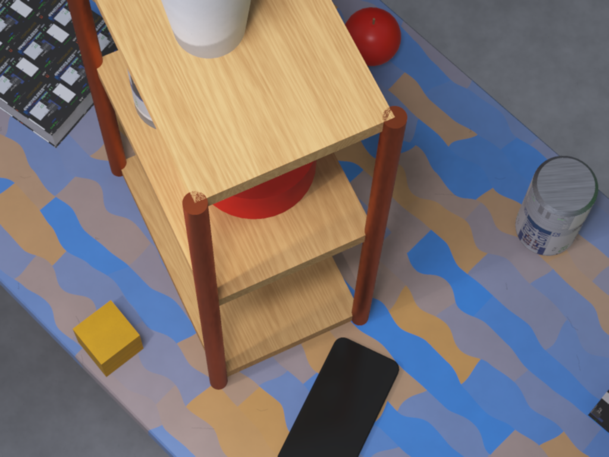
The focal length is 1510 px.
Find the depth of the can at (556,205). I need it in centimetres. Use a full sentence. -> In camera coordinates, the can at (556,205) has a depth of 149.2 cm.
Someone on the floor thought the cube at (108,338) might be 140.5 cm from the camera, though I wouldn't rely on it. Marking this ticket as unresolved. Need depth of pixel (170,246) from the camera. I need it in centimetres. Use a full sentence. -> The range from the camera to pixel (170,246) is 158.1 cm.
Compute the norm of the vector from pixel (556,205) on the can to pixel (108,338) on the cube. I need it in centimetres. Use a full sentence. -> As the crow flies, pixel (556,205) on the can to pixel (108,338) on the cube is 46.5 cm.
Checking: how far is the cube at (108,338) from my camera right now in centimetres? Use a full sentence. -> The camera sees the cube at (108,338) at a depth of 151.2 cm.
